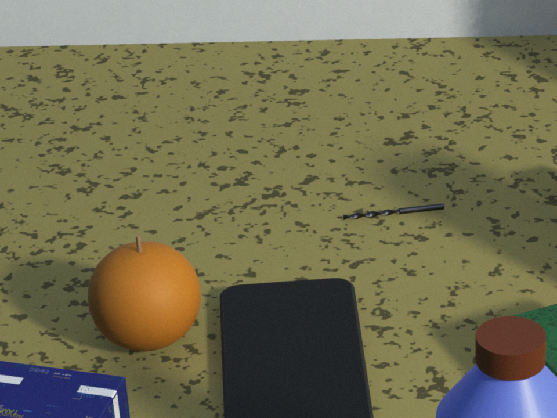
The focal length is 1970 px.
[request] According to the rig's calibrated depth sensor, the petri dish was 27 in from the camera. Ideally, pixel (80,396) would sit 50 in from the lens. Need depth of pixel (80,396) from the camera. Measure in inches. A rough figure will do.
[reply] 39 in
